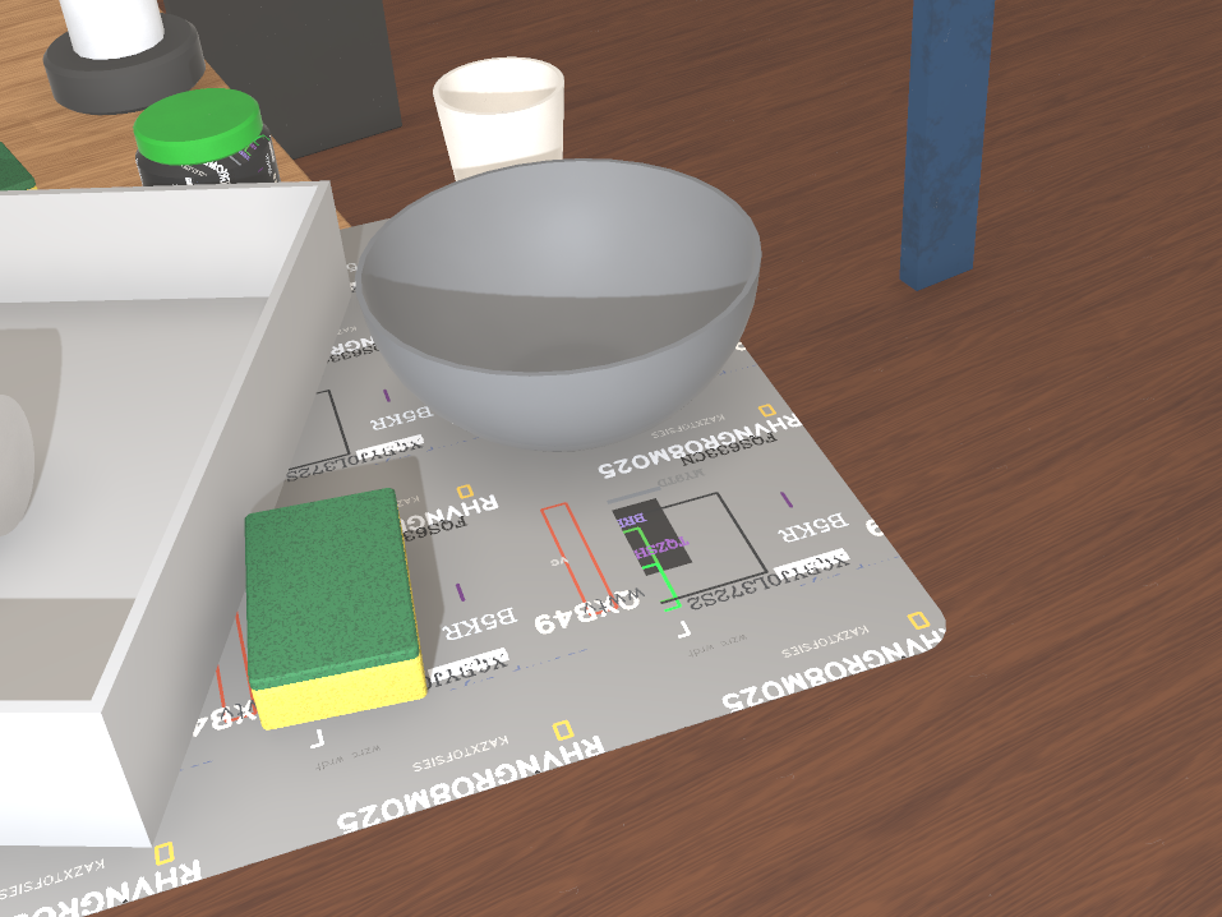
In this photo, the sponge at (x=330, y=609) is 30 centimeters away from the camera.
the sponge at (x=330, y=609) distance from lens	30 centimeters
